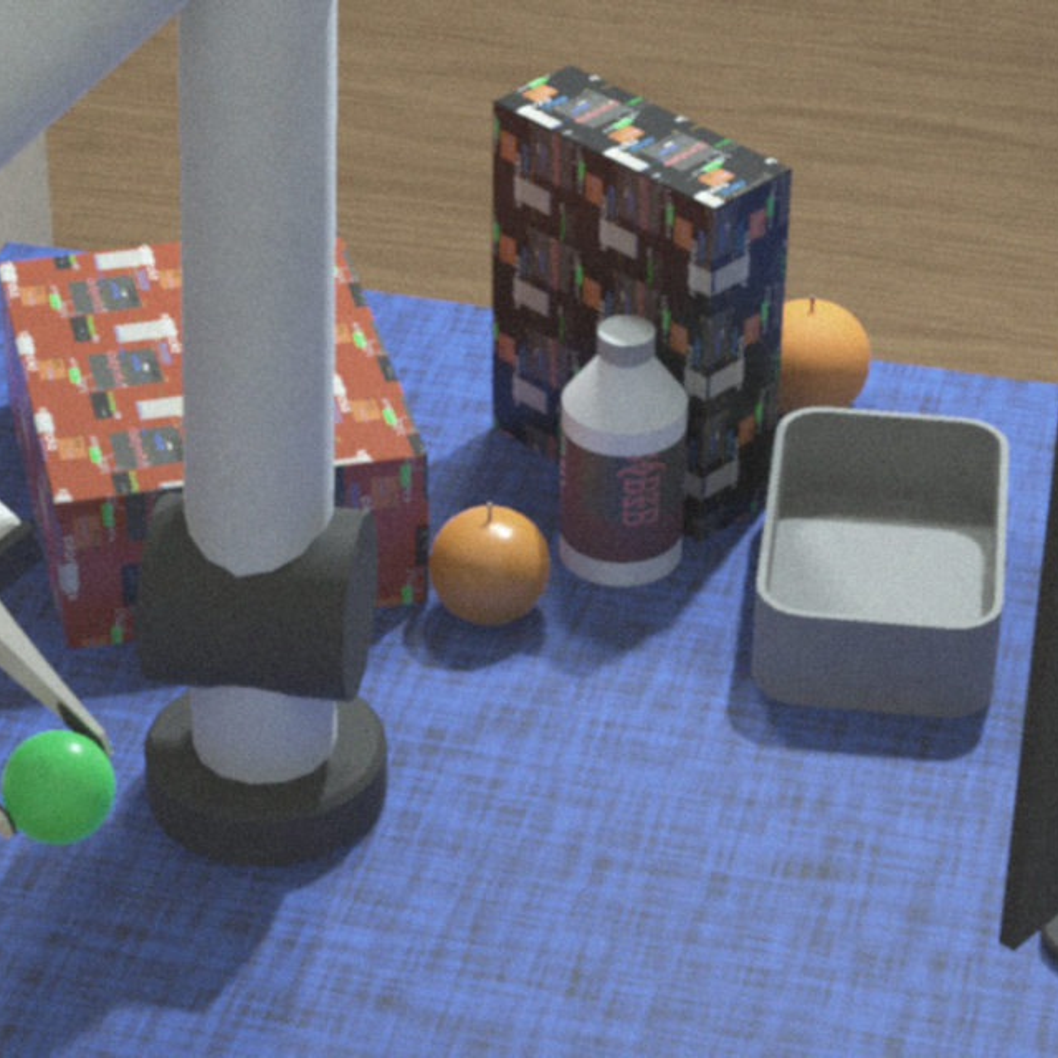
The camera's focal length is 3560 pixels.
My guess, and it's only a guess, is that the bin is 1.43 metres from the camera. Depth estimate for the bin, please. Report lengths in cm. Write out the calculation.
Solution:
Physical span ≈ 12.9 cm
Opposite edges: (761, 550), (1002, 571)
Span in the image = √((1002 − 761)² + (571 − 550)²) = 242 px
Depth = focal length × physical span / span in the image = 3560 × 12.9 / 242 = 189.8 cm
